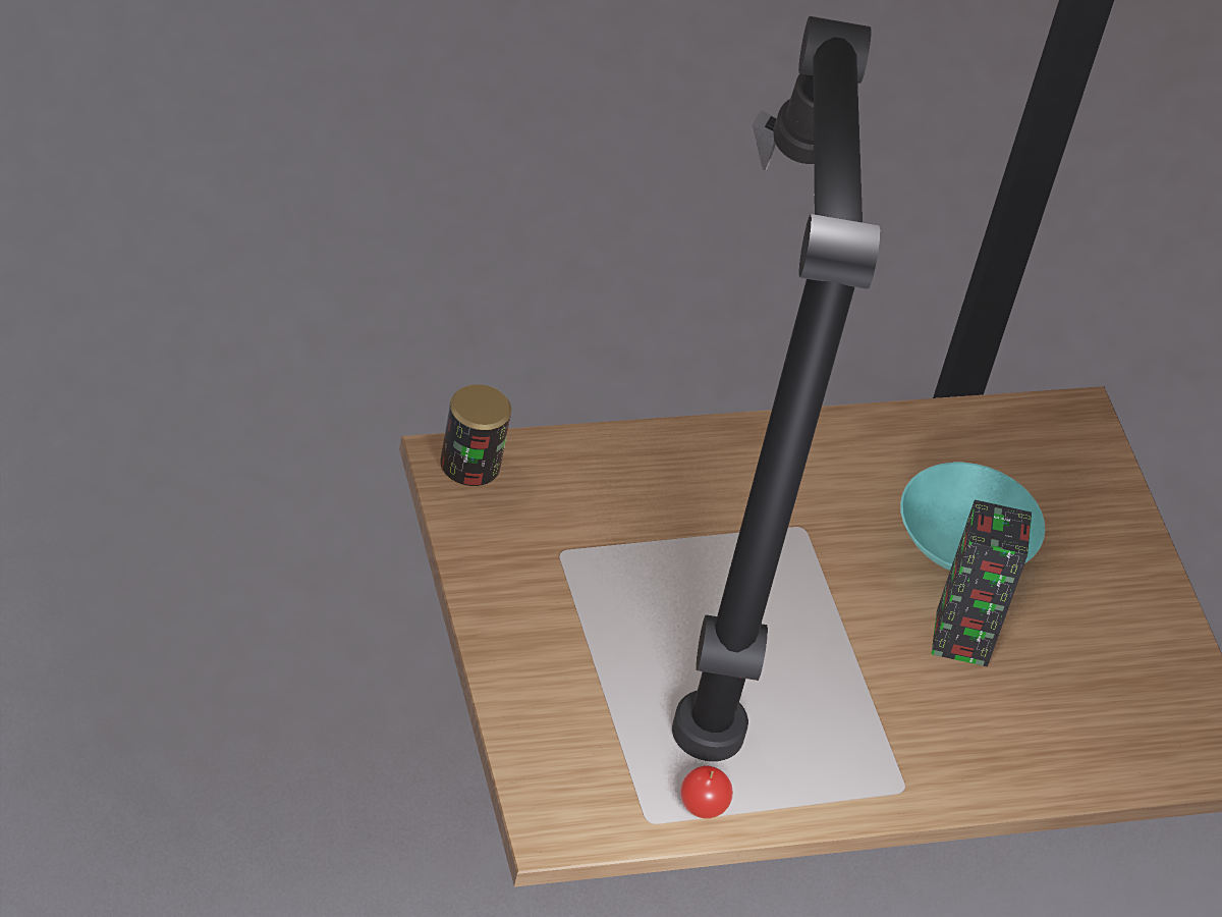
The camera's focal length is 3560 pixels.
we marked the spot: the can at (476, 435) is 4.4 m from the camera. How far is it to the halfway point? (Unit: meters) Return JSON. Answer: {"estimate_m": 2.2}
